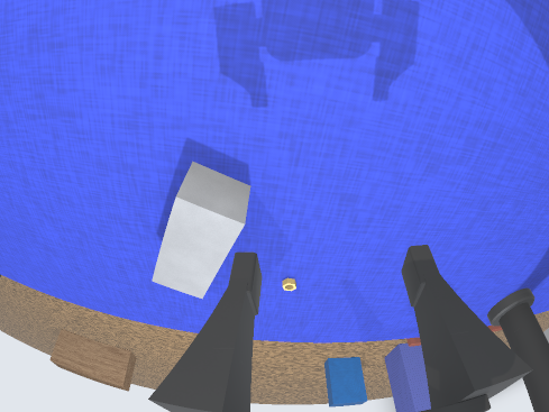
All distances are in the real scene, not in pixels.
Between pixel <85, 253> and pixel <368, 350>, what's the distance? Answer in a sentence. It comes to 257 cm.
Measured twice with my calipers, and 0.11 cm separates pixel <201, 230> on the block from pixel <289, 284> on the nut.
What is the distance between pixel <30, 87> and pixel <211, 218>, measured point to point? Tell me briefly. Around 19 cm.
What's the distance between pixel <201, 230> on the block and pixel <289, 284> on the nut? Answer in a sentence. About 13 cm, going by the photo. Is 0.11 cm a typo?
